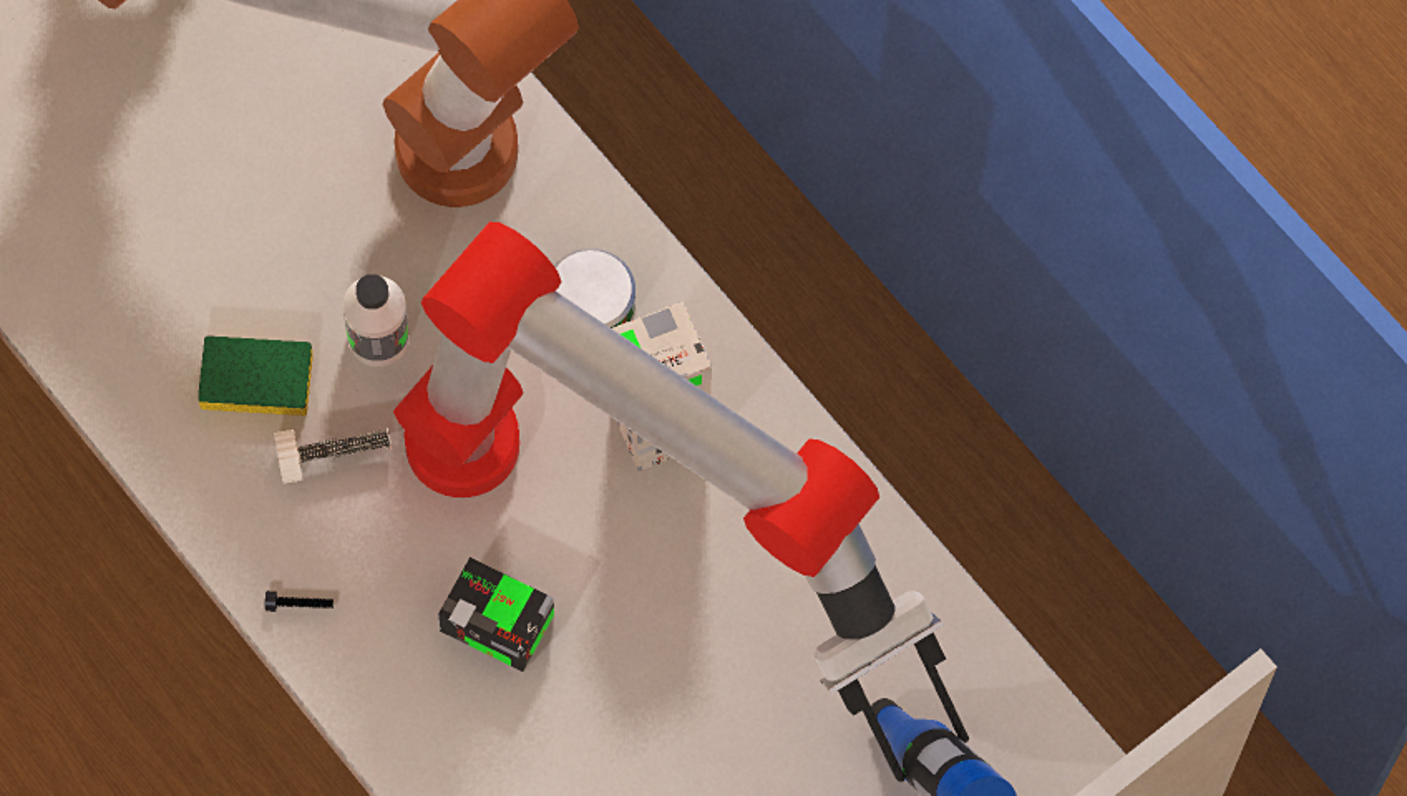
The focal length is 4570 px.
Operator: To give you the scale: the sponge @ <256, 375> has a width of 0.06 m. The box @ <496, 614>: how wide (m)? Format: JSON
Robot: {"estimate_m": 0.08}
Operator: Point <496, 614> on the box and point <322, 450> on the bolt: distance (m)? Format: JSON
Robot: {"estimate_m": 0.2}
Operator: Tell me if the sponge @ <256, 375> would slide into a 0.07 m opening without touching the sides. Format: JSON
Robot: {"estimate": true}
